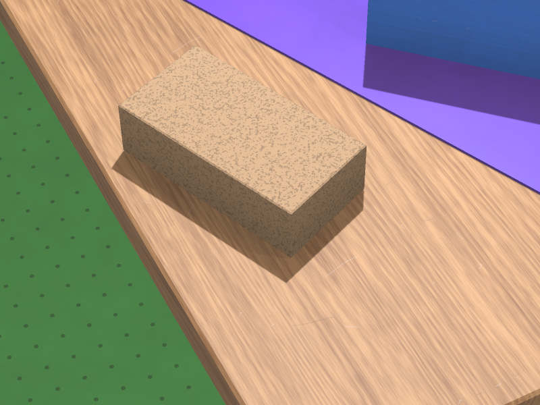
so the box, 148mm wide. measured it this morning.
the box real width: 148mm
